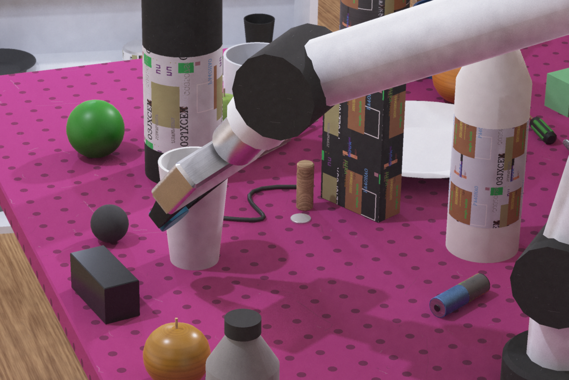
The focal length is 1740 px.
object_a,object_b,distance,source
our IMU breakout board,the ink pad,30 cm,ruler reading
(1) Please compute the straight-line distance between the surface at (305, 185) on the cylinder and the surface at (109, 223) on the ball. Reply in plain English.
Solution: Roughly 22 cm.
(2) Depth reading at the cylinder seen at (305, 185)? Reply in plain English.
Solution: Estimated at 187 cm.
